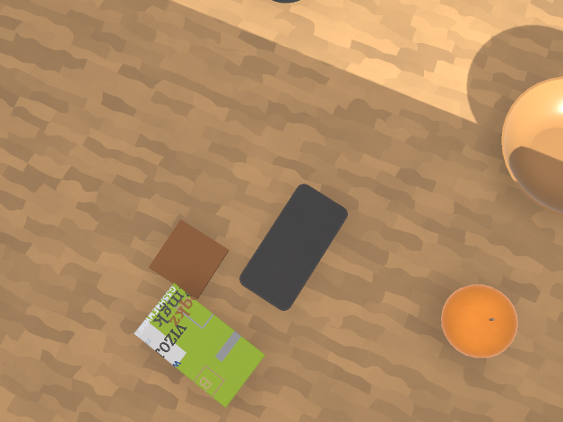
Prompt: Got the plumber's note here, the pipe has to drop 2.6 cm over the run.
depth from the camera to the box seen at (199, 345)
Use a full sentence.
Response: The distance between the lens and the box seen at (199, 345) is 77 cm.

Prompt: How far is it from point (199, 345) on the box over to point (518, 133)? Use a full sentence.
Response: Taking depth into account, point (199, 345) on the box and point (518, 133) are 47 cm apart.

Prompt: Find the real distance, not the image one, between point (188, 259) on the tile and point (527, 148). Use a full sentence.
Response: Point (188, 259) on the tile and point (527, 148) are 44.3 cm apart.

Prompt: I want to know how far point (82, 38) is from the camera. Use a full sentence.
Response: The camera sees point (82, 38) at a depth of 89.7 cm.

